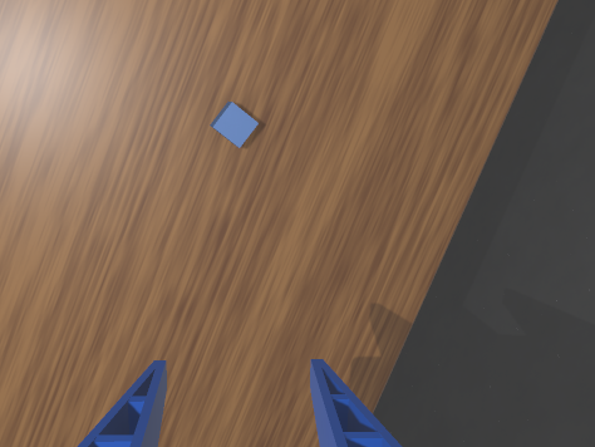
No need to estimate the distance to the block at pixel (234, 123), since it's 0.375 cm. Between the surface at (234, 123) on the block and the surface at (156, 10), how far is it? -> 0.082 m
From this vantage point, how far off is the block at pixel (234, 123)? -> That 0.375 cm doesn't fit this picture. I'd estimate 0.375 m.
